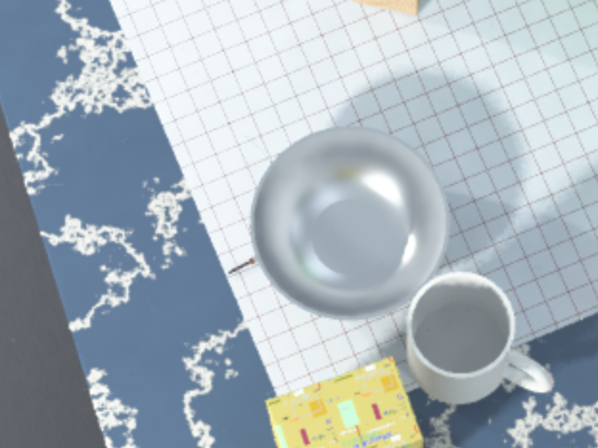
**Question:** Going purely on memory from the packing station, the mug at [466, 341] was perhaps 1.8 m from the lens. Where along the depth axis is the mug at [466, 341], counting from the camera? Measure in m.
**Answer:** 2.31 m

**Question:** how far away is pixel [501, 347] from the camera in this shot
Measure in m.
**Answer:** 2.31 m

